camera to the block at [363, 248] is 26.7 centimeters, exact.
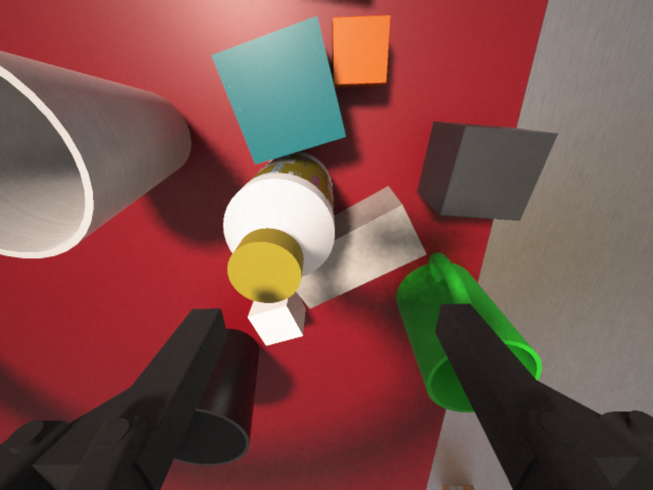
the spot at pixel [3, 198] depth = 18.3 centimeters
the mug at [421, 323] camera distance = 29.1 centimeters
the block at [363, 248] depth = 26.7 centimeters
